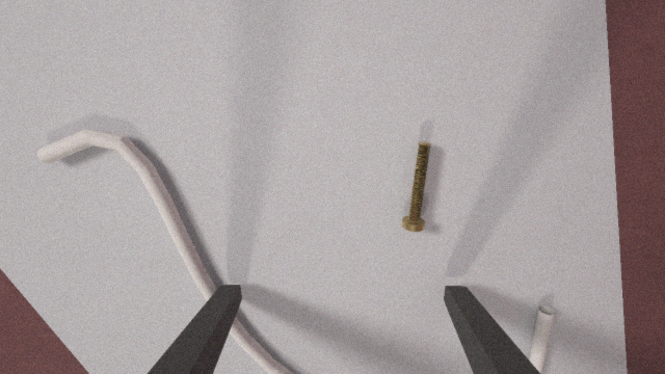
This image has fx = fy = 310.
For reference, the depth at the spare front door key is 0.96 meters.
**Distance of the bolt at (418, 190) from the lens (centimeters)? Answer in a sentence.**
Seen from the camera, the bolt at (418, 190) lies at a depth of 10.1 cm.

